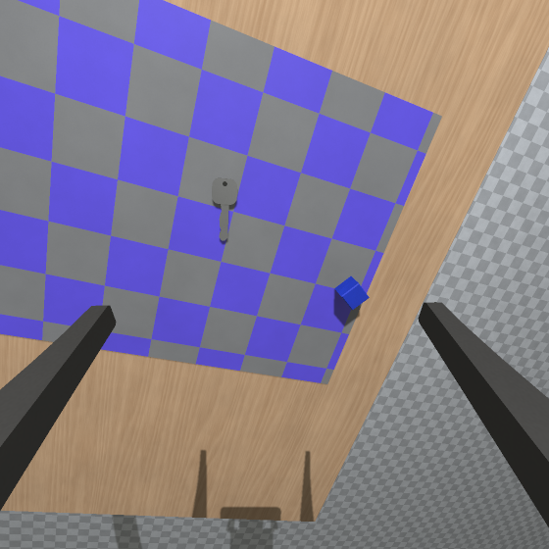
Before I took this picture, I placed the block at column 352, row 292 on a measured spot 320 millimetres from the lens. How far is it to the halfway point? 160 millimetres
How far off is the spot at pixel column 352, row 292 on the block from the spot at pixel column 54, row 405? 279 millimetres
